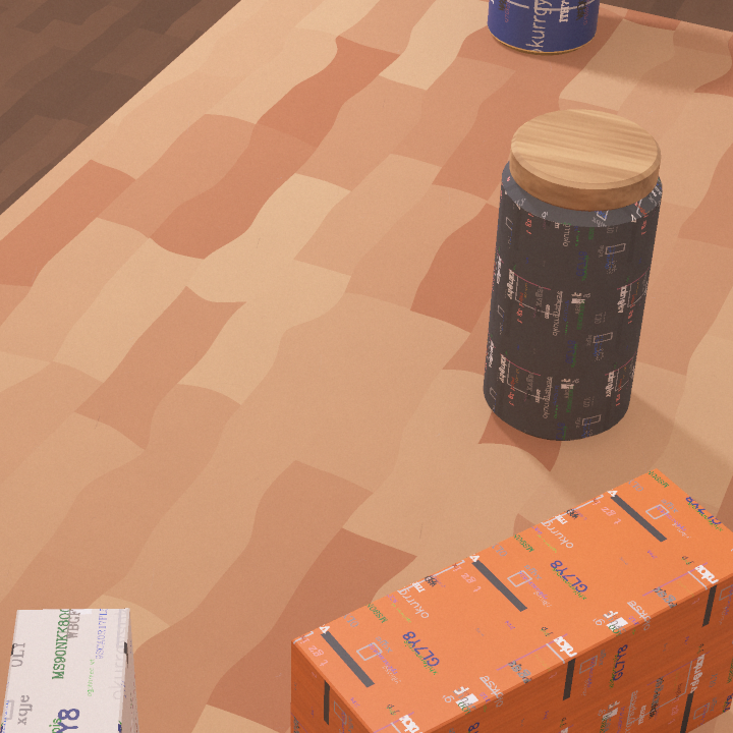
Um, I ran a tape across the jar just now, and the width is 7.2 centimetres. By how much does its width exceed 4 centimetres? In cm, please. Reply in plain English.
It works out to 3.2 centimetres.
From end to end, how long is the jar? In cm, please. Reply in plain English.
Along its longest axis, the jar measures 16.1 centimetres.
